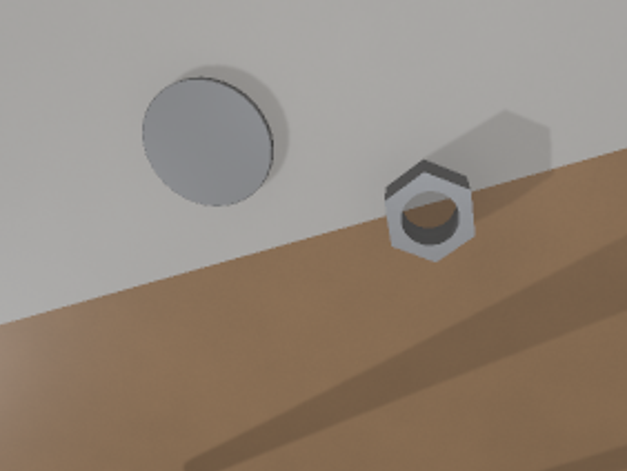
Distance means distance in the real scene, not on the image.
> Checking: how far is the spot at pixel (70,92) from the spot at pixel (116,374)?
approx. 6.7 cm
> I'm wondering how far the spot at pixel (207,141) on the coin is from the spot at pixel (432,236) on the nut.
approx. 4.7 cm
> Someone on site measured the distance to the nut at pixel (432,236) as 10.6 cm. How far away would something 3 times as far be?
31.8 cm
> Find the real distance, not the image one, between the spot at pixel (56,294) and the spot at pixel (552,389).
approx. 11.6 cm
